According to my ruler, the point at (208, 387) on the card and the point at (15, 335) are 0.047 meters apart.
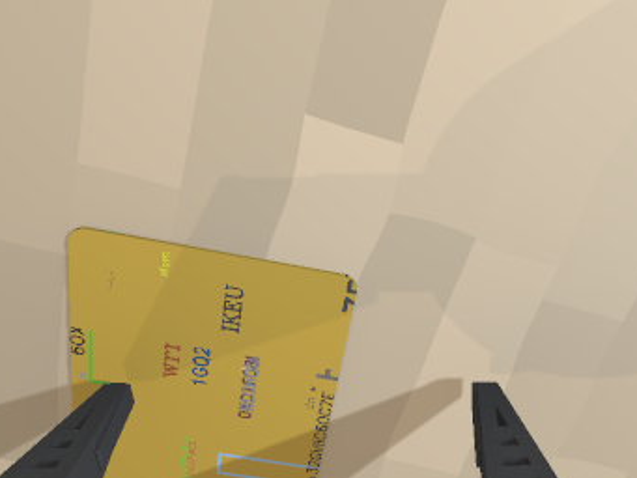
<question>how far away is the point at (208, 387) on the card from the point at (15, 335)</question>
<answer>It's 0.047 meters.</answer>
